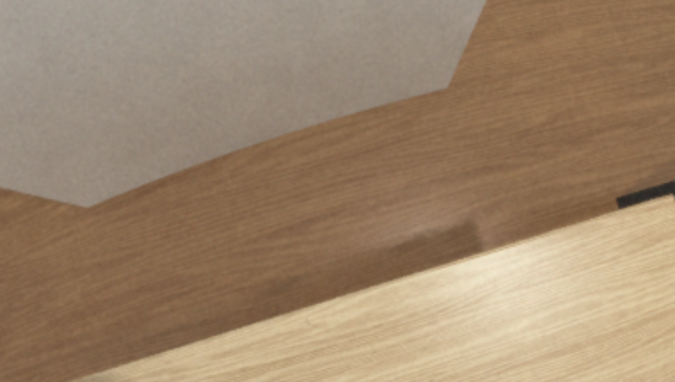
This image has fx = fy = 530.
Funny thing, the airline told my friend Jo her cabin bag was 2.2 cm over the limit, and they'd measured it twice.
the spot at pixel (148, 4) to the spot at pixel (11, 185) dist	47 cm
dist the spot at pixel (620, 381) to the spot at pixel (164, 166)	85 cm
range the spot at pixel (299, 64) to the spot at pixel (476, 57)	46 cm
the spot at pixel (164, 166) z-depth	97 cm
